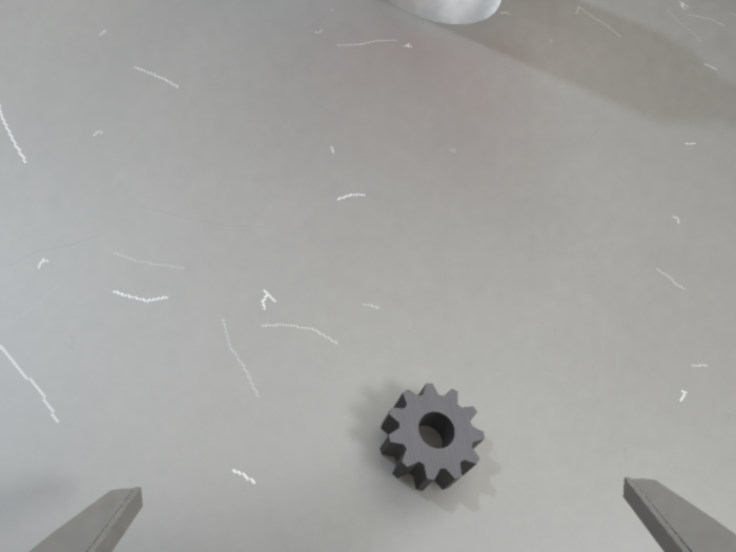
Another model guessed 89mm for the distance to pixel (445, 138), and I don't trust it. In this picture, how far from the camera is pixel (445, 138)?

Depth: 249mm.

